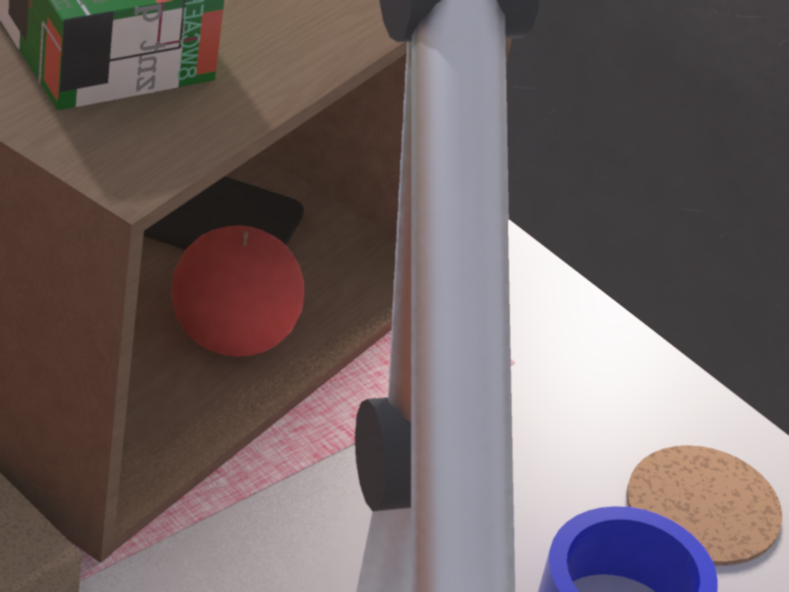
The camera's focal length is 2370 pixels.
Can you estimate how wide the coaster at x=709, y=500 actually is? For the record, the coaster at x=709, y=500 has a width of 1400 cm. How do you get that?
1400 cm can't be right, so I'll go by the picture.
Distance ≈ 143.7 cm
Edge pixels: (646, 456), (773, 543)
Size in the image = √((773 - 646)² + (543 - 456)²) = 154 px
True size = distance · size in the image / focal length = 143.7 · 154 / 2370 = 9.3 cm
